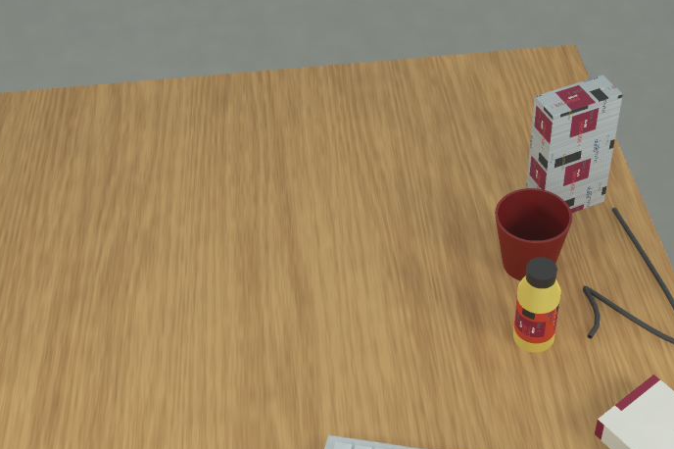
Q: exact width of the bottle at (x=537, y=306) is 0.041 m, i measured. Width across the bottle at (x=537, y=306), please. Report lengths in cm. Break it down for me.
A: Physical span ≈ 4.1 cm (your figure)
No estimate is needed, so the answer is 4.1 cm.
